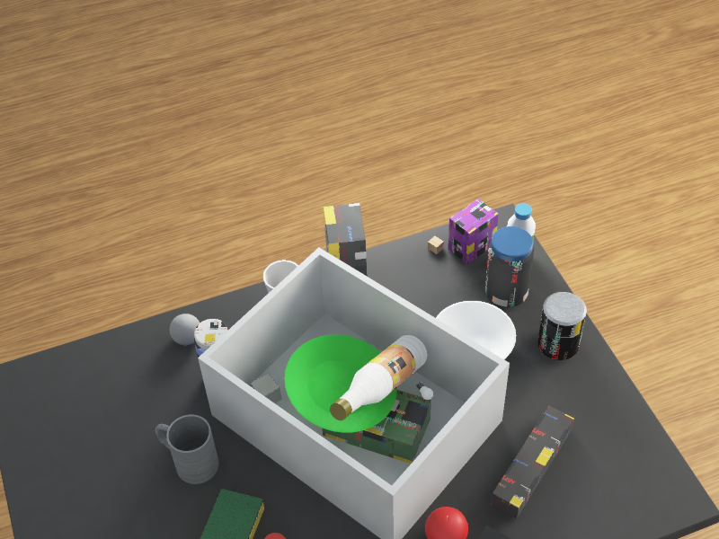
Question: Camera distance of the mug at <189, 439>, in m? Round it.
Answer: about 1.8 meters

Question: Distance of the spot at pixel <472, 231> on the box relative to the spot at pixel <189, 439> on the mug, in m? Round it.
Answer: about 0.6 meters

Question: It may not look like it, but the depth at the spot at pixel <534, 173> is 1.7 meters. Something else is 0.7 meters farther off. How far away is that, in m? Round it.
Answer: 2.4 meters

